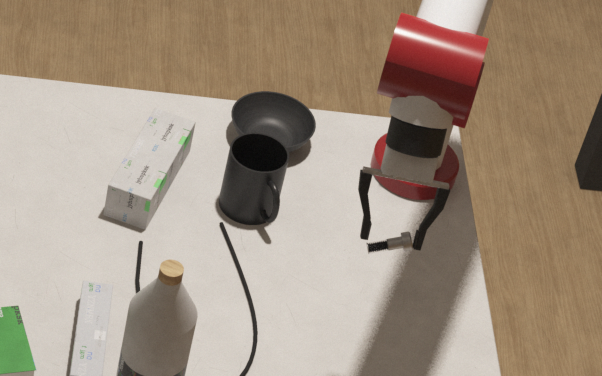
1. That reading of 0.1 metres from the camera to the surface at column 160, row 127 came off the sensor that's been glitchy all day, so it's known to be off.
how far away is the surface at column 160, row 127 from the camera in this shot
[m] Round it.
2.9 metres.
